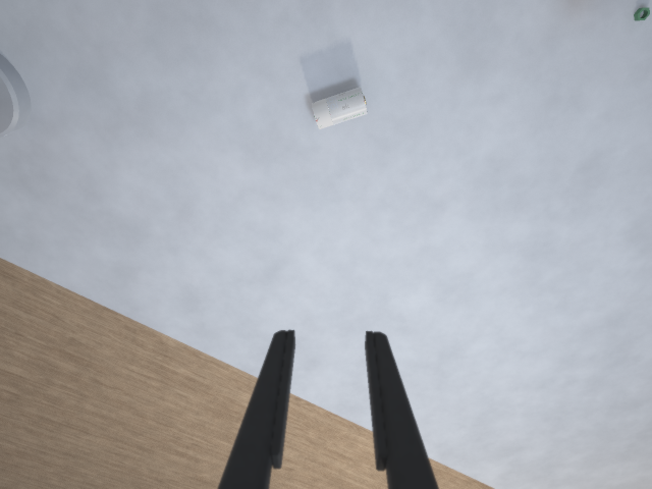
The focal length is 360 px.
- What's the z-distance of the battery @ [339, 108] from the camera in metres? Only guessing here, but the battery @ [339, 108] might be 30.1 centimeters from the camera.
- Roughly 0.343m.
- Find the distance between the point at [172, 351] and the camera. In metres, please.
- Roughly 1.56m.
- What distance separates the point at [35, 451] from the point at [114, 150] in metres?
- Roughly 2.448m.
